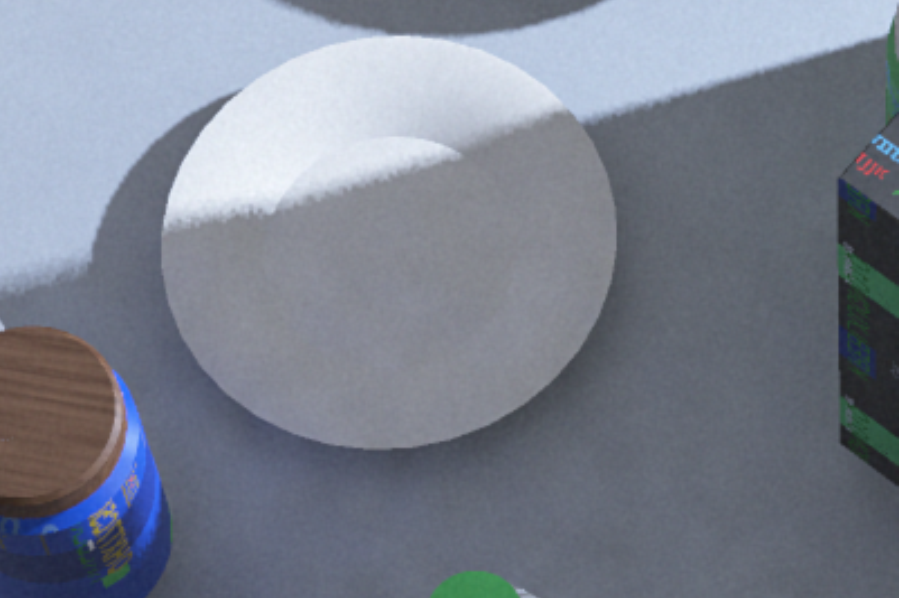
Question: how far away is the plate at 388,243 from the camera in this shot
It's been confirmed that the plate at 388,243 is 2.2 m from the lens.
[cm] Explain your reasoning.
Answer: Distance = 220.0 cm (given)
No estimate is needed, so the answer is 220.0 cm.
